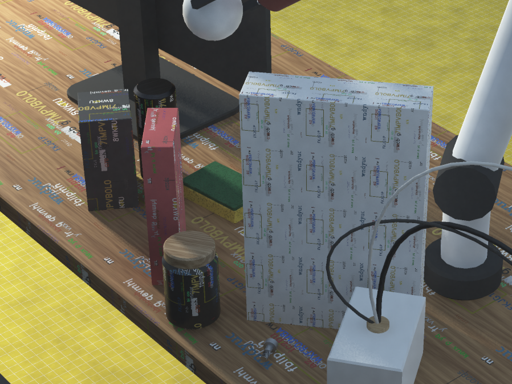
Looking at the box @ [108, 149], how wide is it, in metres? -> 0.06 metres
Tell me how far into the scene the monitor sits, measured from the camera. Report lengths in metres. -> 1.95 metres
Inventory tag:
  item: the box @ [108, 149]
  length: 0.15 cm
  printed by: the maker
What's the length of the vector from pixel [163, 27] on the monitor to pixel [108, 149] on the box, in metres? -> 0.26 metres
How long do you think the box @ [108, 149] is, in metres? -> I think there's been a mix-up: it looks like 0.15 metres, not 0.15 cm.
